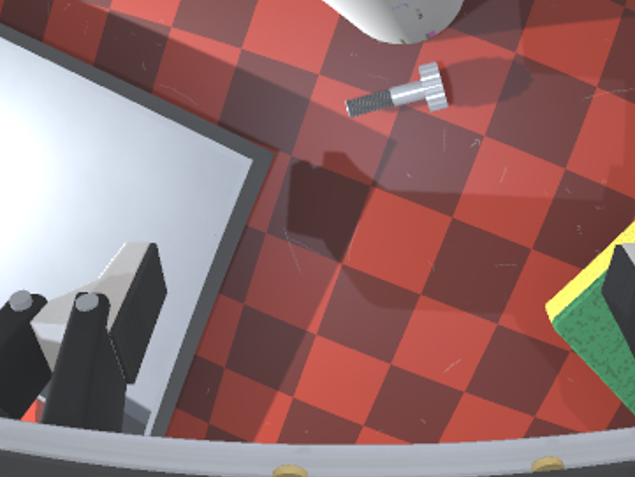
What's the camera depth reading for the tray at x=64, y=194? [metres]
0.28 meters.
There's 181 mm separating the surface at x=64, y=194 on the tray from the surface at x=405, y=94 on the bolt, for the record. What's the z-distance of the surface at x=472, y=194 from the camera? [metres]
That's 0.237 meters.
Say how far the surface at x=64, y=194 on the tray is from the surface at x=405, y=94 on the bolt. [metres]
You said it's 0.181 meters.
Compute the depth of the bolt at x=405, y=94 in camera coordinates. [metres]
The depth is 0.221 meters.
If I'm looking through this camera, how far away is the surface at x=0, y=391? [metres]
The depth is 0.092 meters.
